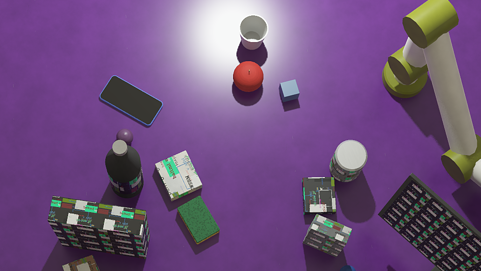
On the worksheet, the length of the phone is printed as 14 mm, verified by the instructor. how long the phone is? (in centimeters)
14 mm can't be right. It looks like about 14 cm.
